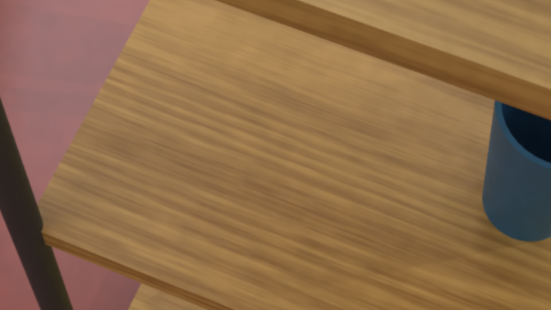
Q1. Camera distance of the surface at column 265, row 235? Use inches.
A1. Approx. 28 inches.

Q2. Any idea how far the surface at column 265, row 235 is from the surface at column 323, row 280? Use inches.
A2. Approx. 1.6 inches.

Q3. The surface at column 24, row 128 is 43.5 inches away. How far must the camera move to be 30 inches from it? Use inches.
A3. 13.5 inches.

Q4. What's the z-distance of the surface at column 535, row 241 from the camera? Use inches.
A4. Approx. 28 inches.

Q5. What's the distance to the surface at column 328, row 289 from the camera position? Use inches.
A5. Approx. 27.5 inches.

